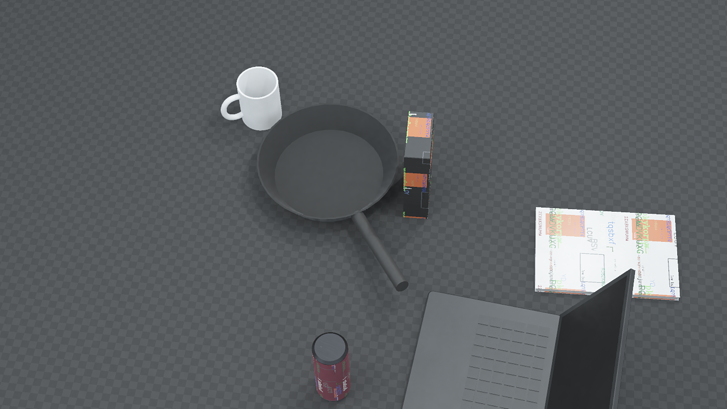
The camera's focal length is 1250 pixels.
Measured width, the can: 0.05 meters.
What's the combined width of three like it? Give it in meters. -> 0.15 meters
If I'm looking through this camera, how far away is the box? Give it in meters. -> 1.92 meters
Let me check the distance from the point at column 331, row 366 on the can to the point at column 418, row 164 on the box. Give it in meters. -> 0.35 meters
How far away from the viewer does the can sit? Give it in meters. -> 1.77 meters
